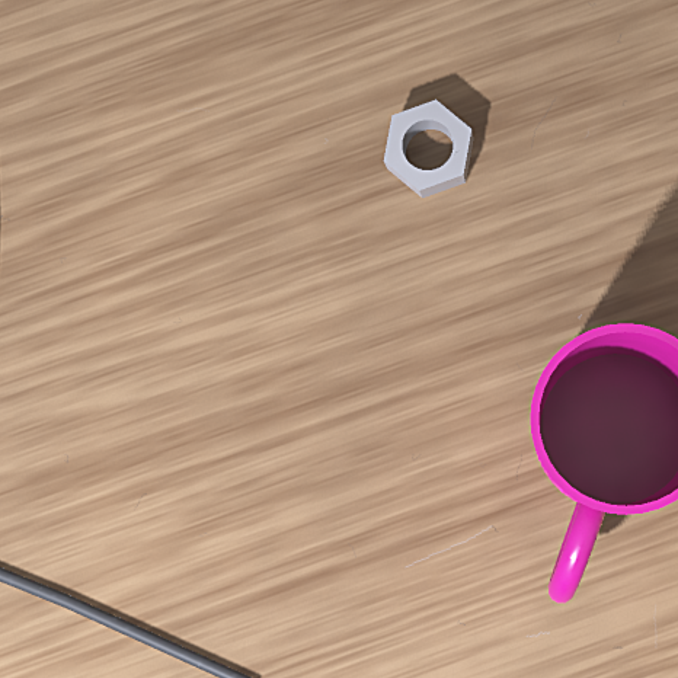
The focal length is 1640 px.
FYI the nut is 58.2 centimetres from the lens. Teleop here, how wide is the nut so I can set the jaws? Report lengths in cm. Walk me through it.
Depth = 58.2 cm, as given
Edges: (385, 164), (471, 133)
Size in the image = √((471 − 385)² + (164 − 133)²) = 91 px
Actual size = depth × size in the image ÷ focal length = 58.2 × 91 ÷ 1640 = 3.2 cm
